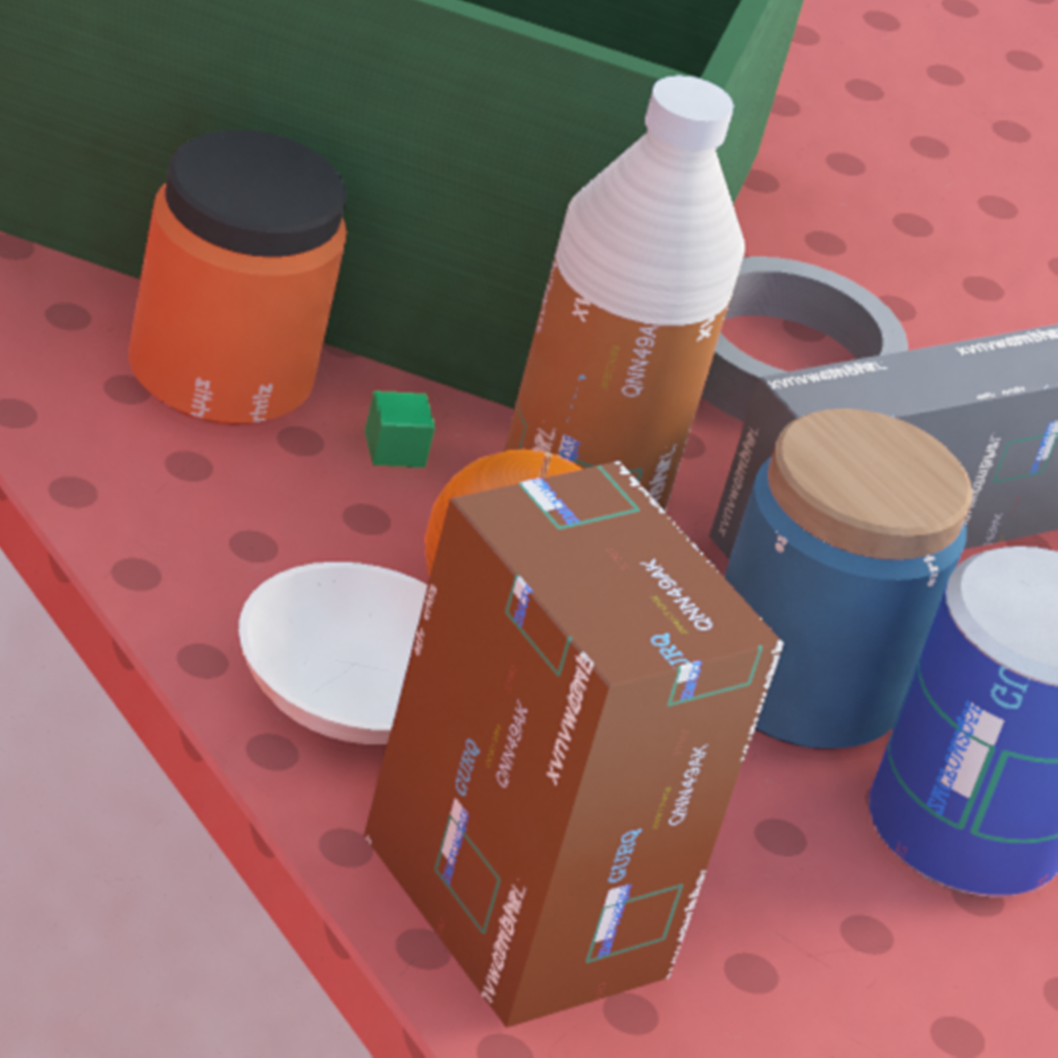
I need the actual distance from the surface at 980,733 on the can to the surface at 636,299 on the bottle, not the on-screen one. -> 0.21 m
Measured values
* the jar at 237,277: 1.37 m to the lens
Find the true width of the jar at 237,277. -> 0.08 m
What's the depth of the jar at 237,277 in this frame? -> 1.37 m
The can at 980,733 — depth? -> 1.23 m
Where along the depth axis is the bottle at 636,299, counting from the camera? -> 1.31 m
